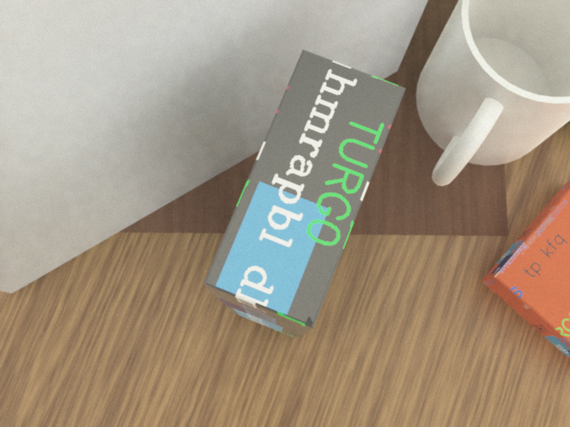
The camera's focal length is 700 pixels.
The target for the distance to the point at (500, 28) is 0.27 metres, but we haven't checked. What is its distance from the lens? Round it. 0.42 metres.
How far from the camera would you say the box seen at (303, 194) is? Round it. 0.24 metres.
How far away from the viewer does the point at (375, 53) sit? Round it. 0.37 metres.
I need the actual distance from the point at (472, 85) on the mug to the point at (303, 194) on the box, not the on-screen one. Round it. 0.14 metres.
